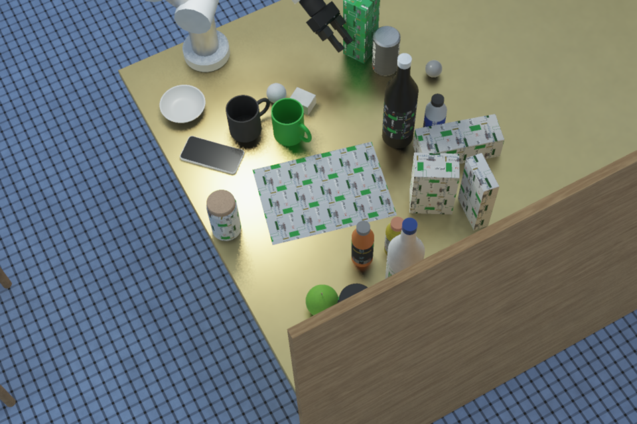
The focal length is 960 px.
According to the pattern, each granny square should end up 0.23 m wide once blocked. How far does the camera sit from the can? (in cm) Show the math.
Actual span ≈ 12.7 cm
Edge pixels: (385, 75), (387, 26)
Span in the image = √((387 - 385)² + (75 - 26)²) = 49 px
Depth = focal length · actual span / span in the image = 960 · 12.7 / 49 = 248.8 cm
